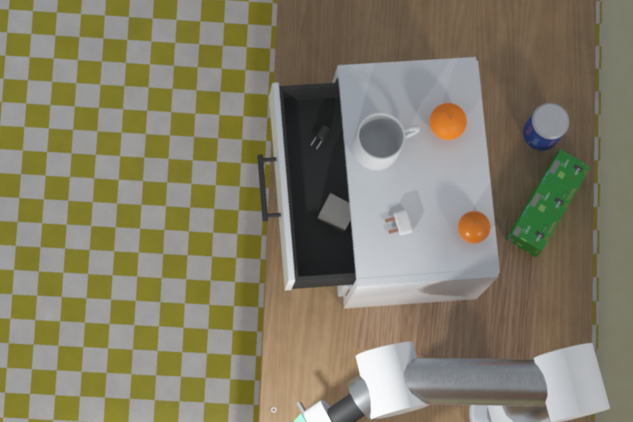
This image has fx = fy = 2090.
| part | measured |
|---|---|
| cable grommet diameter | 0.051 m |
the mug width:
0.09 m
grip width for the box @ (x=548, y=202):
0.07 m
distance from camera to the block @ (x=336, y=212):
3.93 m
